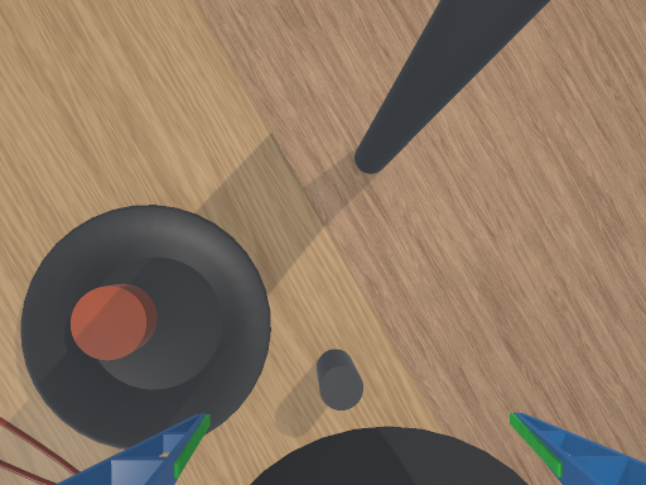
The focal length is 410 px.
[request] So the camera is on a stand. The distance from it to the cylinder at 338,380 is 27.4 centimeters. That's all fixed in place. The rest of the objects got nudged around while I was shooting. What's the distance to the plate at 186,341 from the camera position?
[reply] 31.3 centimeters
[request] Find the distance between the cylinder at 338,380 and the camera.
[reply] 27.4 centimeters
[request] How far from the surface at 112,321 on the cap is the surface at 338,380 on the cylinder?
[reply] 16.2 centimeters
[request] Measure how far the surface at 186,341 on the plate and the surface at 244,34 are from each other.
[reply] 104.5 centimeters
